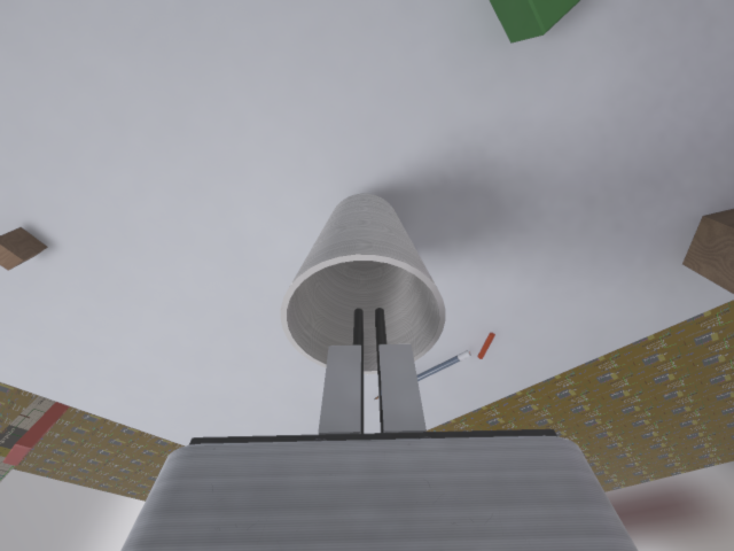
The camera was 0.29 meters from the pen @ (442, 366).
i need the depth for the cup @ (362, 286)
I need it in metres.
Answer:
0.19 meters
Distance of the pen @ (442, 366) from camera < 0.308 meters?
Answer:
yes
